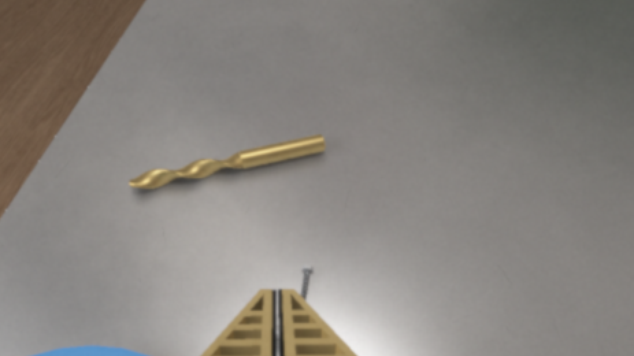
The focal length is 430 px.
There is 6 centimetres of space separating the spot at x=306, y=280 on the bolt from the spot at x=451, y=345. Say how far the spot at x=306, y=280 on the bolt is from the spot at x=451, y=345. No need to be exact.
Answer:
6 centimetres
